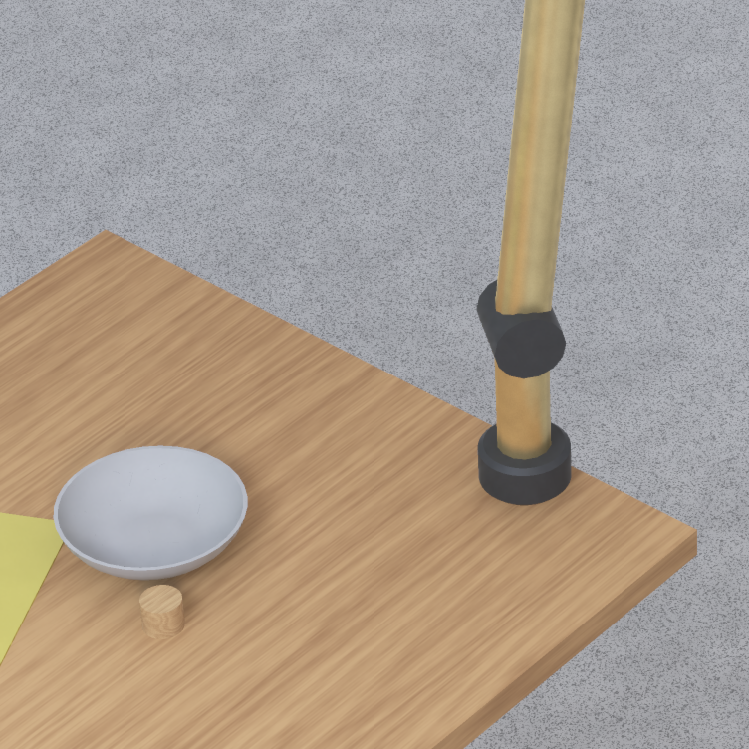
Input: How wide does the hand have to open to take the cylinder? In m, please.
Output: ~0.03 metres
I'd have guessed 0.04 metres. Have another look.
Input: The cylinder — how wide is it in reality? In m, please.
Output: ~0.03 metres
